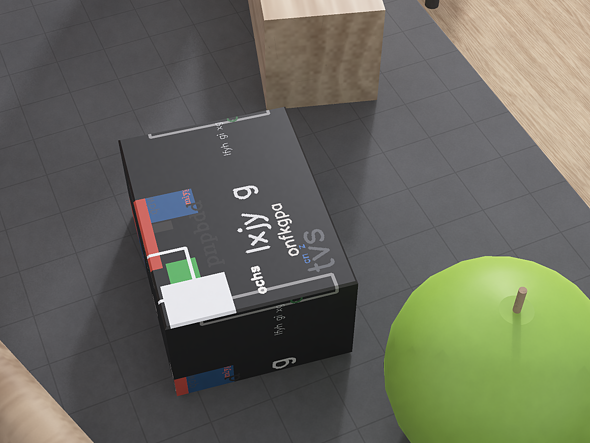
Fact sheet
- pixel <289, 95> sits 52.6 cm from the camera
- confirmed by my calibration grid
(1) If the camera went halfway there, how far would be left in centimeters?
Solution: 26.3 cm
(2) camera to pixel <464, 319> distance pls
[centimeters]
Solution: about 35 cm
